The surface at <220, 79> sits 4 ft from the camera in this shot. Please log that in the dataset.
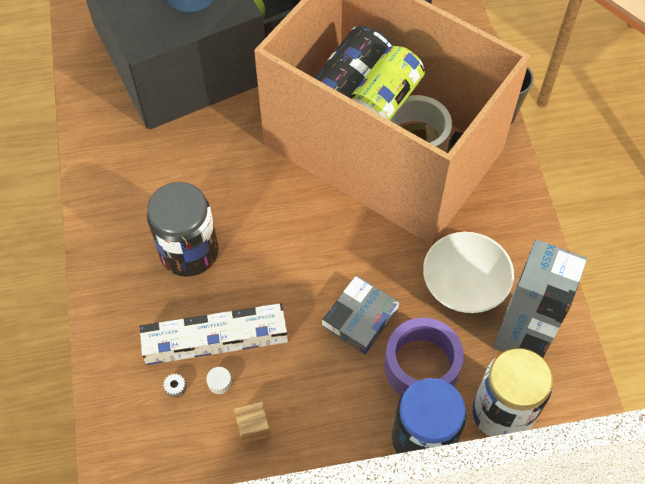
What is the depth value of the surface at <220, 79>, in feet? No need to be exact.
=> 4 ft
